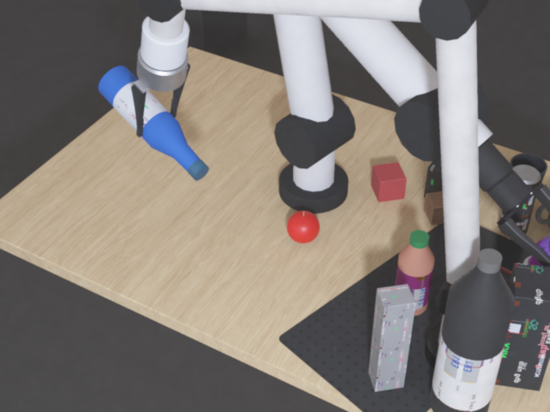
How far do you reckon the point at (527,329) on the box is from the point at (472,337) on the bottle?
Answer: About 0.14m
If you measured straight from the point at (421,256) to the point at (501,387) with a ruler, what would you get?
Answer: About 0.23m
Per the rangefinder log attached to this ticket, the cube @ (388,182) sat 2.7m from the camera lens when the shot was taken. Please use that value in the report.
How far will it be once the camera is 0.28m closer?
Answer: 2.42m
